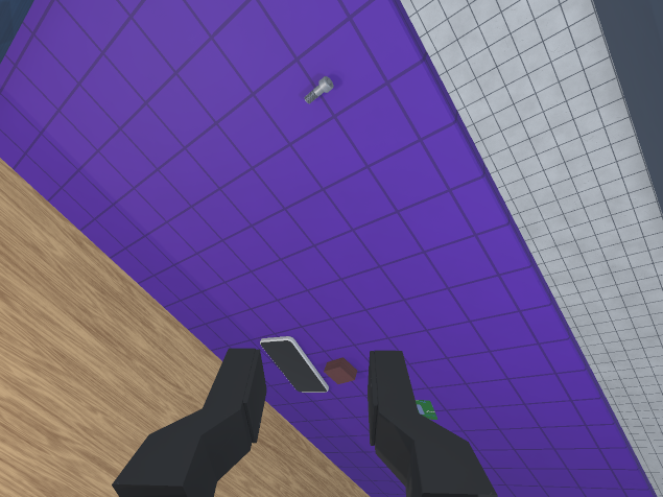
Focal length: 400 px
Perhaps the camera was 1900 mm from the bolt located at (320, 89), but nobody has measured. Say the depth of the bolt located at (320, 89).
359 mm.
